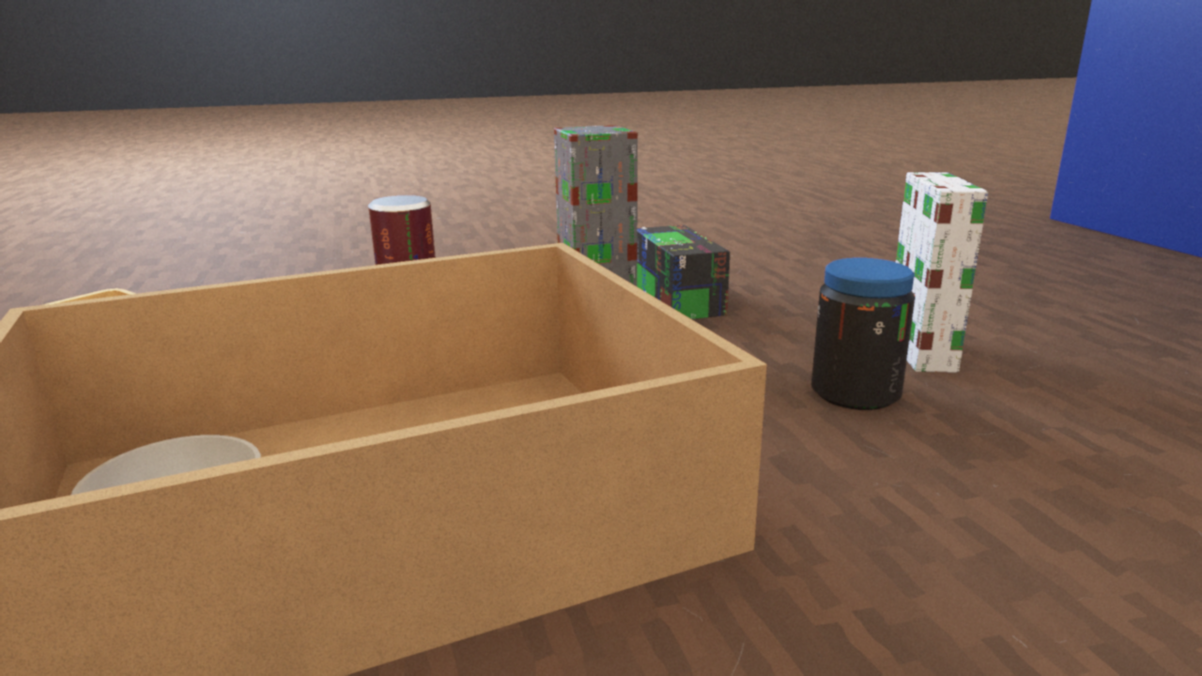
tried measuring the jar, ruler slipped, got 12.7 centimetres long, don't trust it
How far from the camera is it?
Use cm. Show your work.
True size: about 12.2 cm
Opposite edges: (853, 408), (872, 258)
Size in pixels = sqrt((872 - 853)^2 + (408 - 258)^2) = 151 px
Focal length: about 790 px
Depth = focal length * true size / size in pixels = 790 * 12.2 / 151 = 63.8 cm
